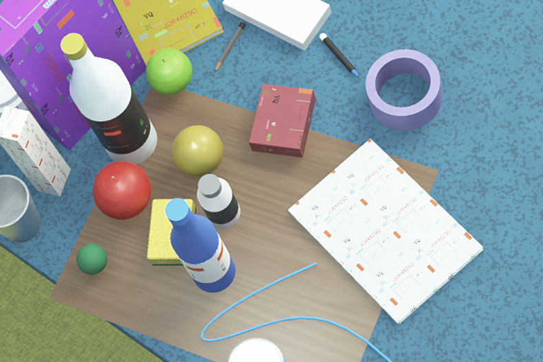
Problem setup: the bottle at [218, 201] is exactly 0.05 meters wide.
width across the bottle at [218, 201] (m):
0.05
